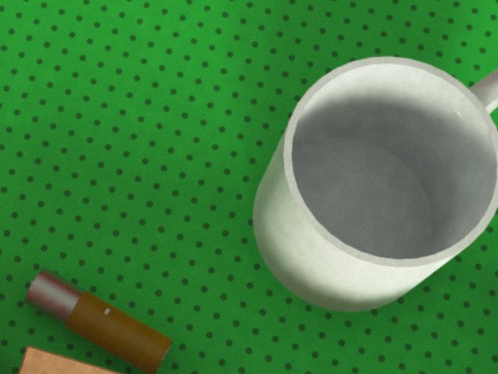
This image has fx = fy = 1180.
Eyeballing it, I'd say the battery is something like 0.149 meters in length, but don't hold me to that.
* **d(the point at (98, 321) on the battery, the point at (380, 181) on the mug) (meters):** 0.145
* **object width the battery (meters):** 0.018
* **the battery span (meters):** 0.065
